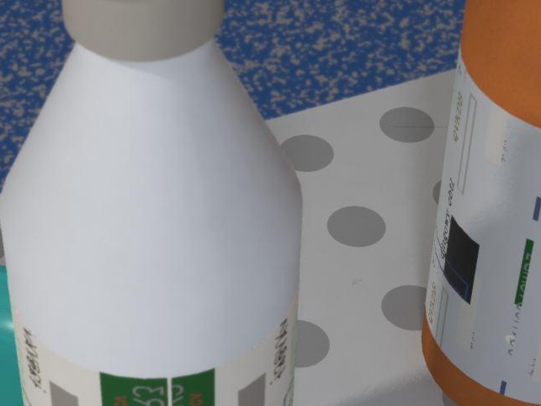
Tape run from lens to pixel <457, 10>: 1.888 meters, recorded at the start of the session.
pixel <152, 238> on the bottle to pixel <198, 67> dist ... 0.031 meters
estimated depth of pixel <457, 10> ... 1.888 meters
